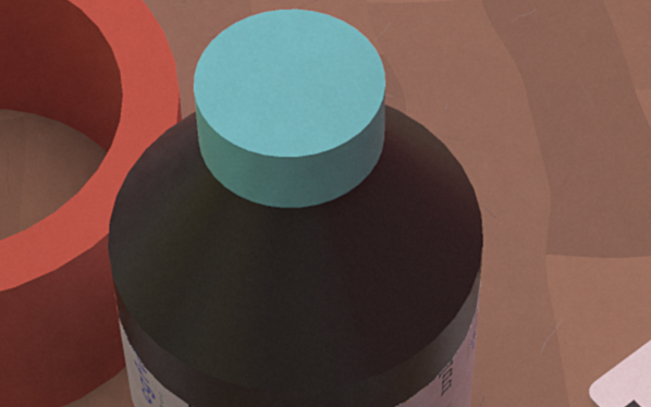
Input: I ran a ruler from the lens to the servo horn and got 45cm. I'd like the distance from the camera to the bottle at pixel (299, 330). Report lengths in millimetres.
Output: around 343 millimetres
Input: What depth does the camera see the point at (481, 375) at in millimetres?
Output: around 455 millimetres
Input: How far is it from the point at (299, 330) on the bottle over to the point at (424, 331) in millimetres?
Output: around 22 millimetres
